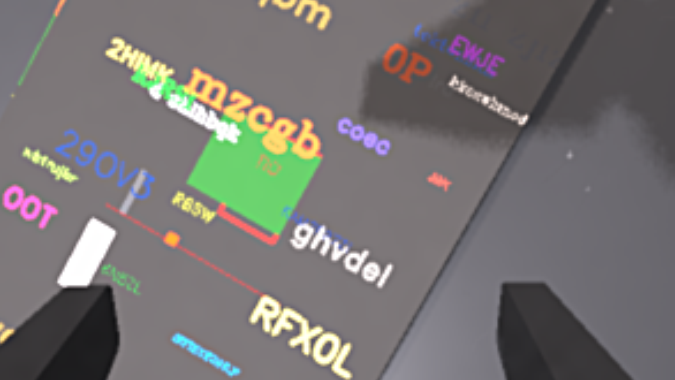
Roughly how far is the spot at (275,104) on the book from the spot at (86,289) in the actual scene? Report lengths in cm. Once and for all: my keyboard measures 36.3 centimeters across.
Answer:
10.3
